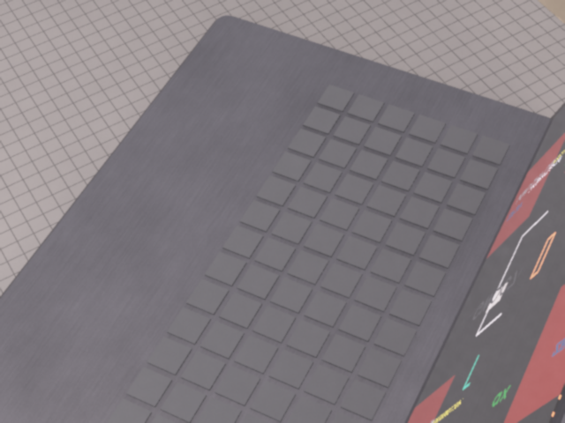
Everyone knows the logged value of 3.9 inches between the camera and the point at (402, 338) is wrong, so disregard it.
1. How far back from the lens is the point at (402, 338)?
21 inches
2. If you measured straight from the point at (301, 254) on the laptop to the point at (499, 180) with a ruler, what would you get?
4.6 inches
